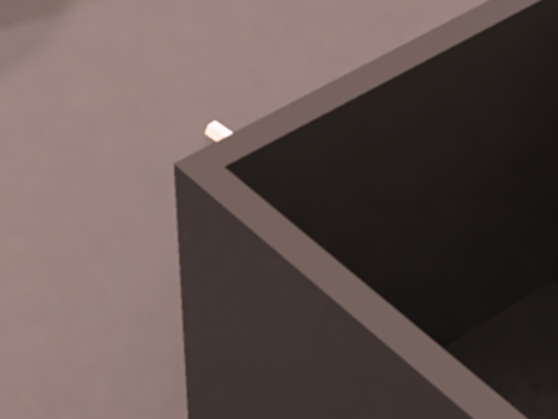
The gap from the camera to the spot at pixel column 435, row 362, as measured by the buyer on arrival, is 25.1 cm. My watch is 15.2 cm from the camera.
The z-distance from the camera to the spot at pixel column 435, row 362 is 25.1 cm.
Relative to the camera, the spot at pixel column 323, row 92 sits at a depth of 29.3 cm.
